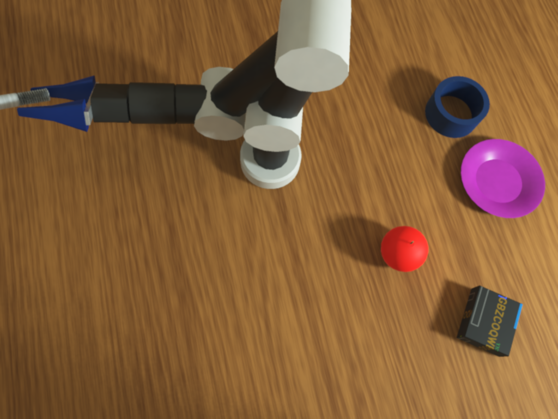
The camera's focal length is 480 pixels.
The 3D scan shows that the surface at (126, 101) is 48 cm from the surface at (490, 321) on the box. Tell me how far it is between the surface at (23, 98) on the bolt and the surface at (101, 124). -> 11.3 cm
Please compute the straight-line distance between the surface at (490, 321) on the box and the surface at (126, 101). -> 48 cm
